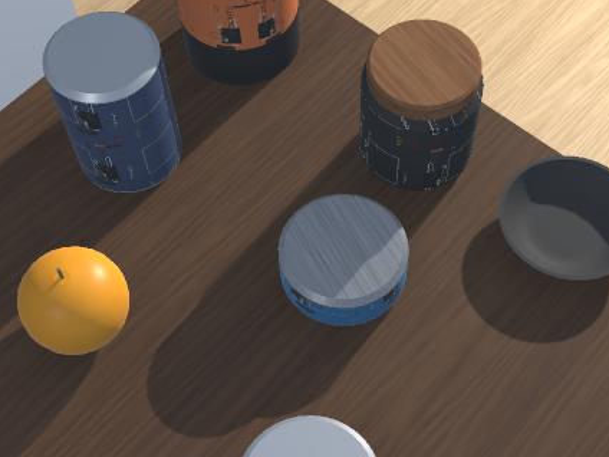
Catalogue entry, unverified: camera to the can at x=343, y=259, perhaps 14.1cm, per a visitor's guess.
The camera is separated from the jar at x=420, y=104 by 65.4cm.
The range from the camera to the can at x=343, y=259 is 67cm.
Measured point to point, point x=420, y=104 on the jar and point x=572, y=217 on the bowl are 14.6cm apart.
